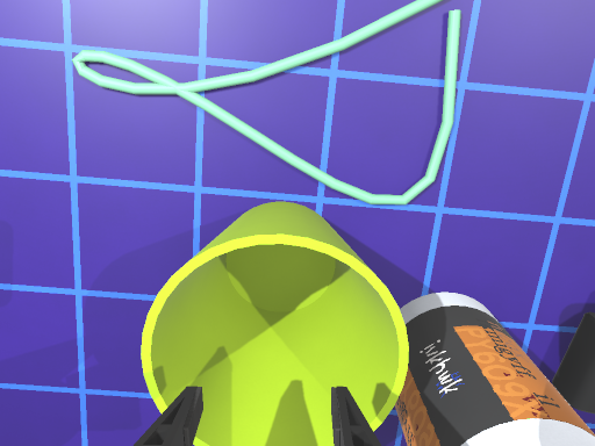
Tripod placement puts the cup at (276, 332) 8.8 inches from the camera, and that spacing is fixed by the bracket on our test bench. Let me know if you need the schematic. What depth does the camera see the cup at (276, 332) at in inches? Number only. 8.8
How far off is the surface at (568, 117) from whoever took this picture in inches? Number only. 8.5
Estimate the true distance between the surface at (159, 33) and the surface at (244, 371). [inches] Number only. 5.7
